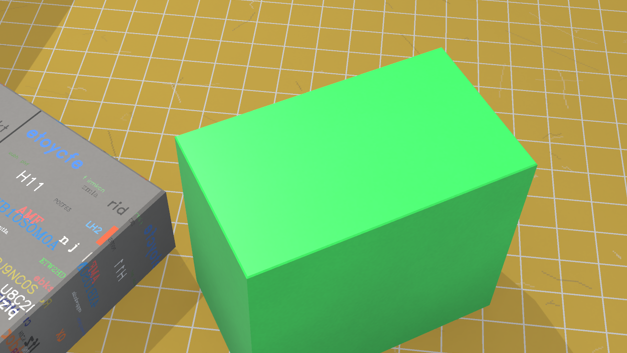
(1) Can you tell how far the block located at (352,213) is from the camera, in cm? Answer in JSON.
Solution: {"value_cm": 18.7}
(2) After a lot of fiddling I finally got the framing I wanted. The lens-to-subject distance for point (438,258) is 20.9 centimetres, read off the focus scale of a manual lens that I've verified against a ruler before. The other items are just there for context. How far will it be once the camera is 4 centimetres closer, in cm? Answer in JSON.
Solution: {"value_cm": 16.9}
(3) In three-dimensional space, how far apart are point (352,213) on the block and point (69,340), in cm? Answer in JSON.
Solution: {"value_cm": 9}
